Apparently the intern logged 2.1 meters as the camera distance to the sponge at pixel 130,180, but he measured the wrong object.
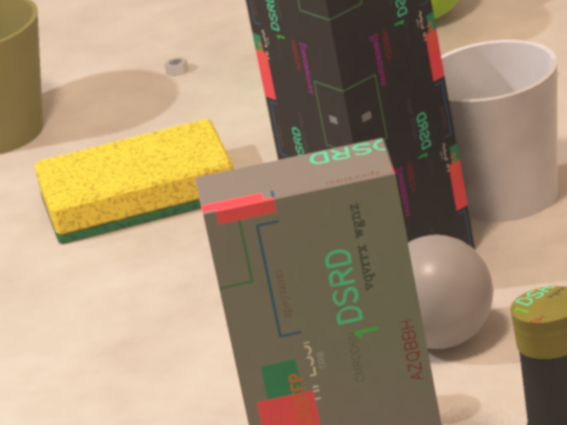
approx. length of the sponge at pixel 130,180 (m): 0.11
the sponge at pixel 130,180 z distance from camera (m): 2.05
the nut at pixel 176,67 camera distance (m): 2.23
